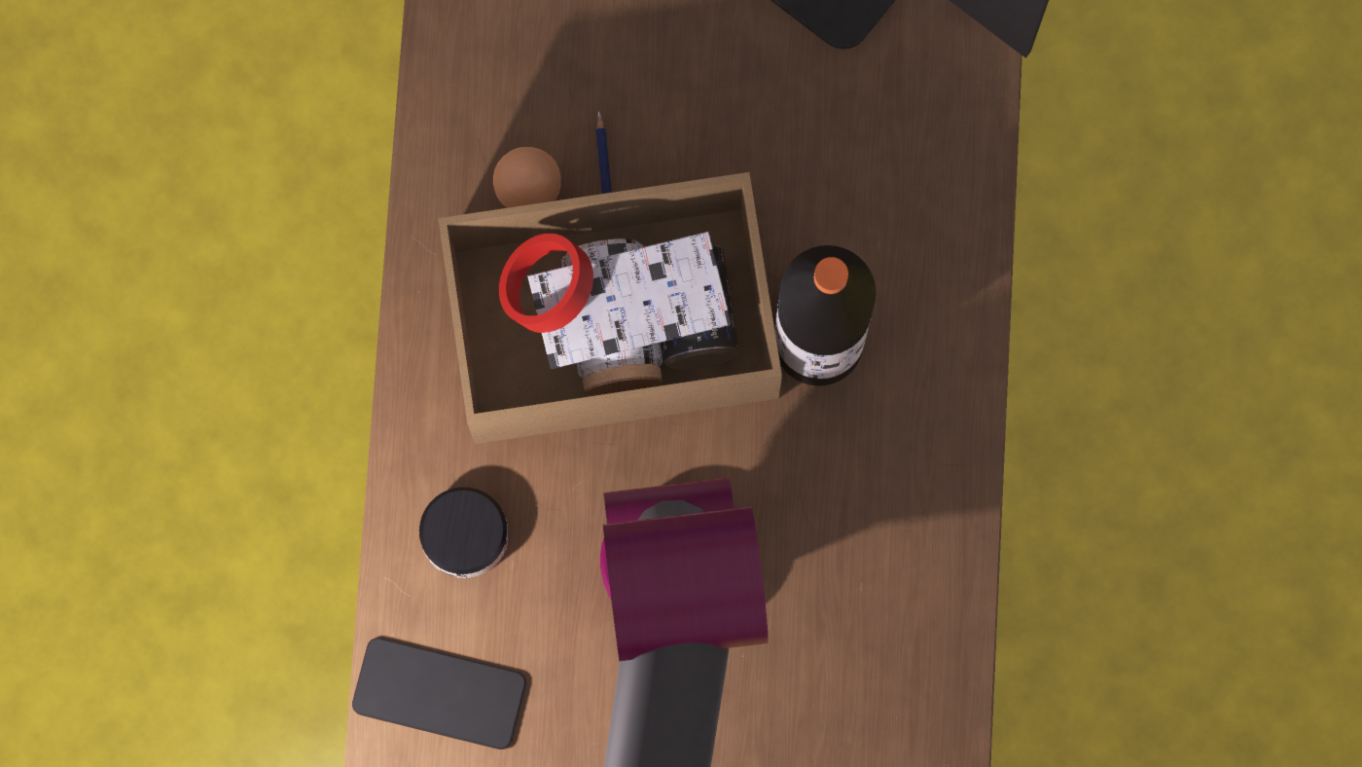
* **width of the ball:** 0.06 m
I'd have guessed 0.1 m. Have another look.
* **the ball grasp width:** 0.06 m
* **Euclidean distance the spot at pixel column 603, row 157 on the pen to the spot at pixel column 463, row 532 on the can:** 0.4 m
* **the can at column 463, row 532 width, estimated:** 0.09 m
